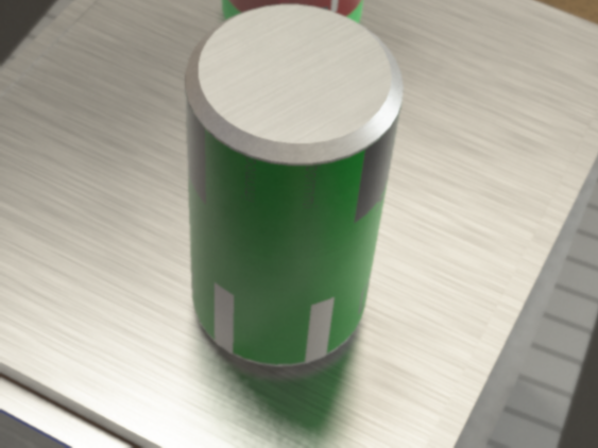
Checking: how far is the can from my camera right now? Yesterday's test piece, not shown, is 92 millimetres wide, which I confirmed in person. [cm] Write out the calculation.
Physical size ≈ 6.3 cm
Endpoints: (188, 185), (386, 185)
Apparent size = 386 − 188 = 198 px
Focal length ≈ 1160 px
Distance from the camera = focal length × physical size ÷ apparent size = 1160 × 6.3 ÷ 198 = 36.9 cm
